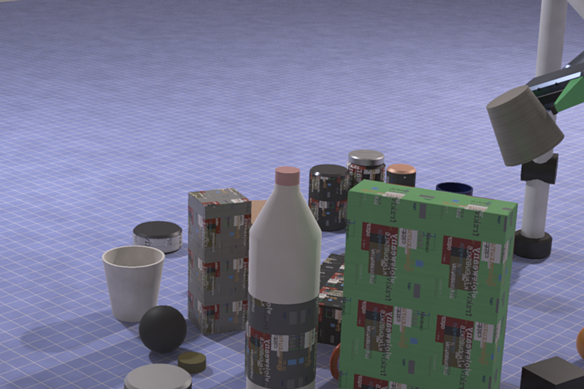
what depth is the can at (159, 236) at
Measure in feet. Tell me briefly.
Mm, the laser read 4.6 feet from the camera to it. According to the information above, 4.6 feet.
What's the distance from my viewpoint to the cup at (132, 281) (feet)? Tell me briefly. The depth is 3.9 feet.
